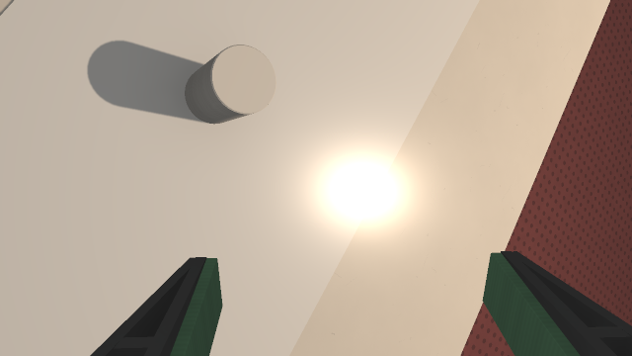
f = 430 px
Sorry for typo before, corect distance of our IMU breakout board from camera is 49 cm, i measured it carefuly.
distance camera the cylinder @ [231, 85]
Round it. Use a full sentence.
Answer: The cylinder @ [231, 85] has a depth from the camera of 22 cm.
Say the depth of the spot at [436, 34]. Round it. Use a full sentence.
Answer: The spot at [436, 34] has a depth from the camera of 37 cm.
